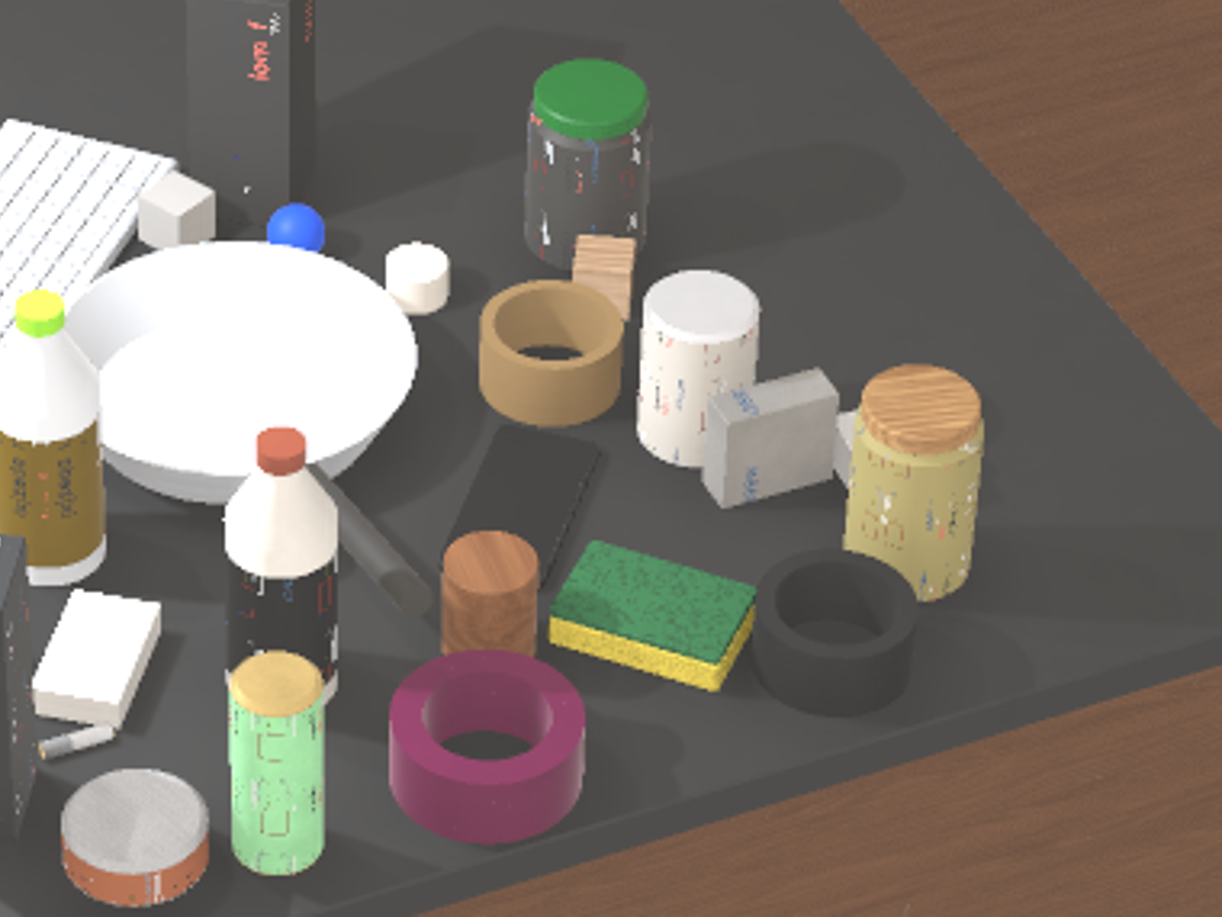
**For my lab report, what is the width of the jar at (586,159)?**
8 centimeters

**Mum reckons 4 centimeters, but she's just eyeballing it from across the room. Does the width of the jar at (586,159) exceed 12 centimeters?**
No

